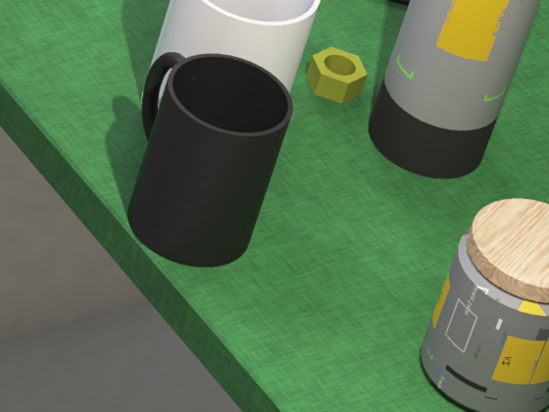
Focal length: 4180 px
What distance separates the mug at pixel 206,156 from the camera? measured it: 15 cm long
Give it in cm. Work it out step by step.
True size = 15.0 cm (your figure)
Opposite edges: (165, 257), (232, 56)
Size in the image = sqrt((232 - 165)^2 + (257 - 56)^2) = 212 px
Depth = focal length * true size / size in the image = 4180 * 15.0 / 212 = 295.8 cm
